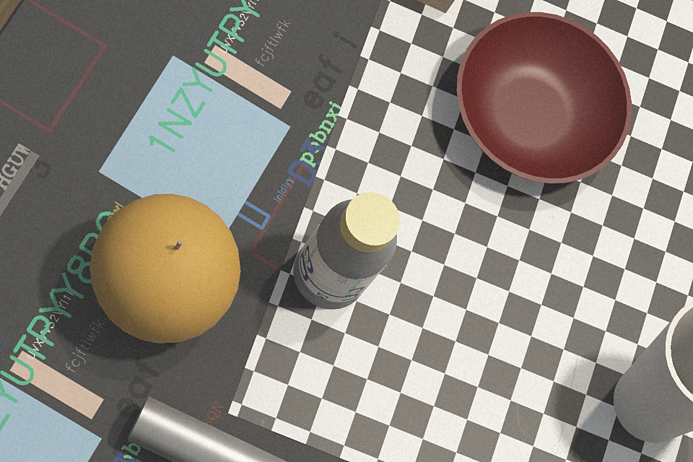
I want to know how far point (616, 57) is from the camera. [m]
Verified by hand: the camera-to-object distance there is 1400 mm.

1.4 m

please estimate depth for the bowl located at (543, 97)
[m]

1.38 m

